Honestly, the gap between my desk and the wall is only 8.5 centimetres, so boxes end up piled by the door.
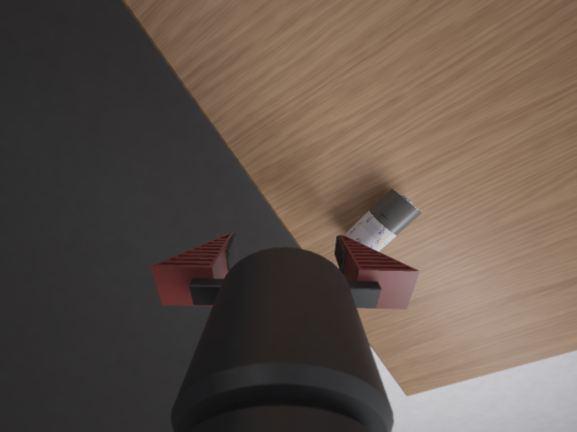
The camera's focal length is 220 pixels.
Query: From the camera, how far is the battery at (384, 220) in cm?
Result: 14.8 centimetres.
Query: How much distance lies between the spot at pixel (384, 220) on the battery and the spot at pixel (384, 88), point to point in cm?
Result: 8.2 centimetres.
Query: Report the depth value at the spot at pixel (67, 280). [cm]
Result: 15 centimetres.
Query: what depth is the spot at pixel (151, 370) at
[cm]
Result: 16.8 centimetres.
